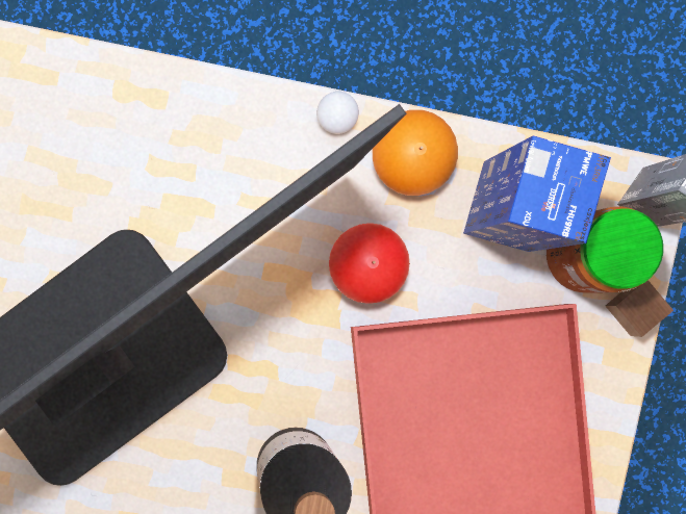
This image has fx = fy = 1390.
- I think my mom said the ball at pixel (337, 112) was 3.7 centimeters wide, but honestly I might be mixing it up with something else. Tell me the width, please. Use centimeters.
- 3.9 centimeters
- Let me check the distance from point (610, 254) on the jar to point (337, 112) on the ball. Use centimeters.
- 28.2 centimeters
